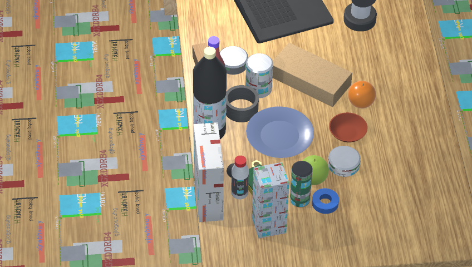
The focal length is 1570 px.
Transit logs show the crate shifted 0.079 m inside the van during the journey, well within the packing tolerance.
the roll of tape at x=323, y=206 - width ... 0.07 m
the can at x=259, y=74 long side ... 0.11 m
